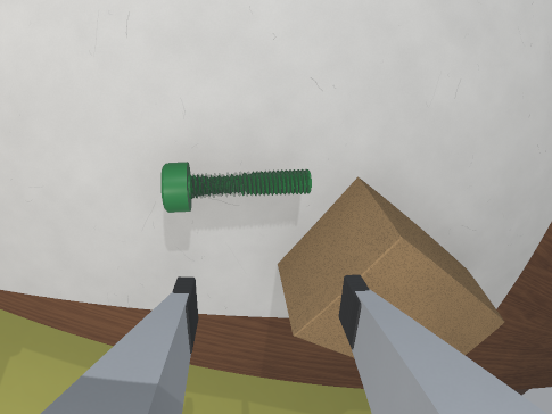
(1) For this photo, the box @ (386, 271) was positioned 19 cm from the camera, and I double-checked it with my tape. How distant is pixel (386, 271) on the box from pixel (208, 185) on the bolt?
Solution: 11.3 cm.
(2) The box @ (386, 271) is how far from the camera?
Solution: 19 cm.
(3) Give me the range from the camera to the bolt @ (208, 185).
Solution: 20.5 cm.
